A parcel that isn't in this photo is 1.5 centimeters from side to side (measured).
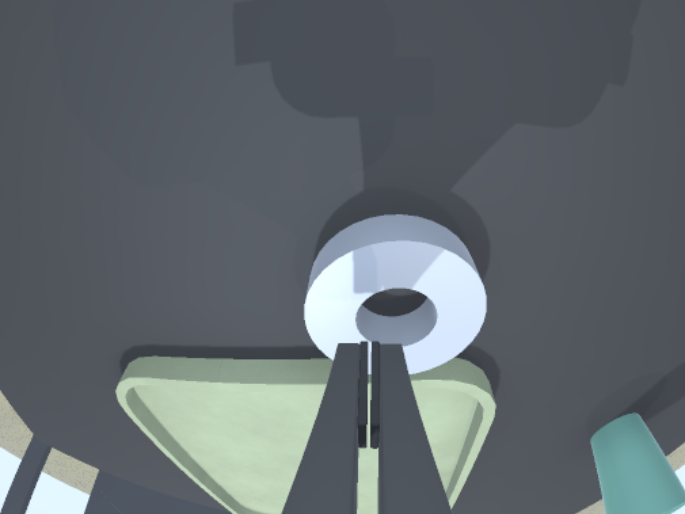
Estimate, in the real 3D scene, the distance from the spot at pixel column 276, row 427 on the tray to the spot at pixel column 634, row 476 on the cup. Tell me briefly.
Around 27.9 centimeters, point to point.

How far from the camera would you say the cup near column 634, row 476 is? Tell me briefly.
Close to 17.5 centimeters.

